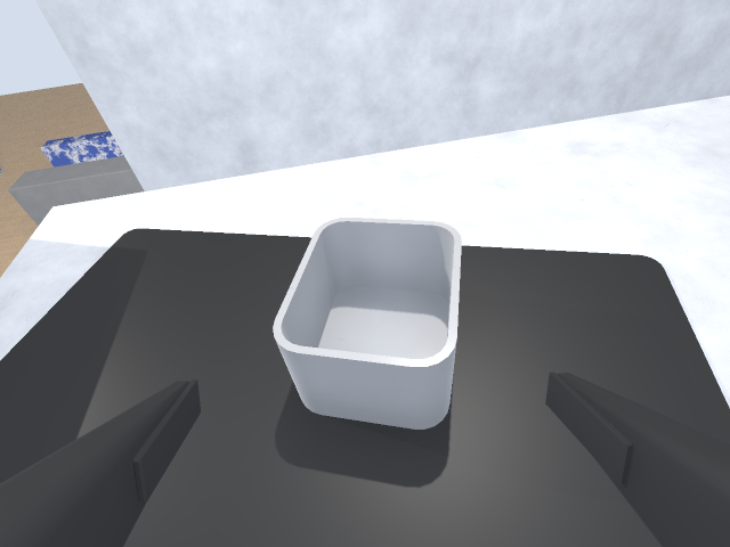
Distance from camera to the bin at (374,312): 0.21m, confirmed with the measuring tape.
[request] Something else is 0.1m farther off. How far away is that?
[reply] 0.31m.
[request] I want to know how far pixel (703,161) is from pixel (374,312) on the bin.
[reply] 0.271m.
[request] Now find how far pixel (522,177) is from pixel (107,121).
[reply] 0.449m.
